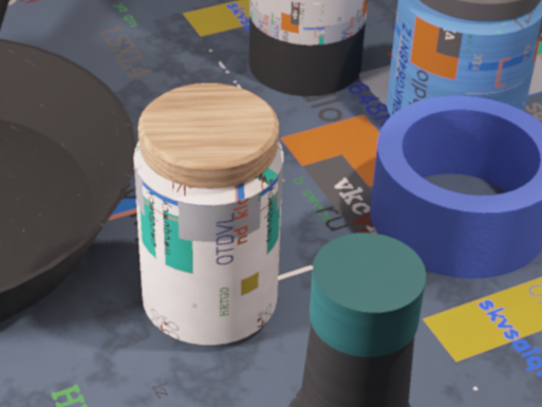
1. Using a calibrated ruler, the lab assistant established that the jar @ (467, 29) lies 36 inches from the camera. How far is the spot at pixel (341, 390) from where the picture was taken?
17.5 inches
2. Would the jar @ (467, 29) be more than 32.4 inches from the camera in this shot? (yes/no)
yes
